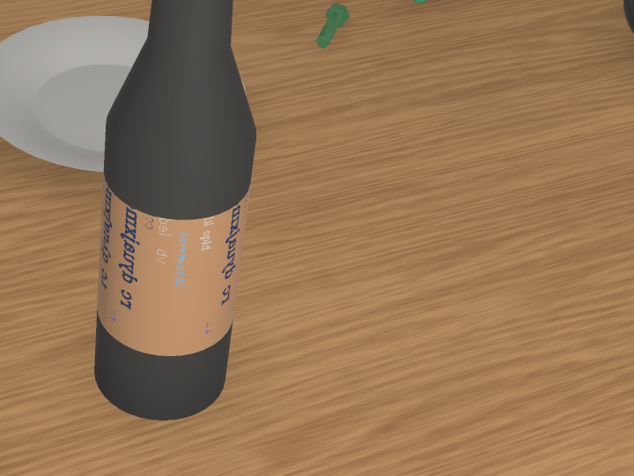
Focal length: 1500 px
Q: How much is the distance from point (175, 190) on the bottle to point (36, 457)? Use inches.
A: 5.5 in.
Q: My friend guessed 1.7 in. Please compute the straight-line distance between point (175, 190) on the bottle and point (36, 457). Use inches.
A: 5.5 in.
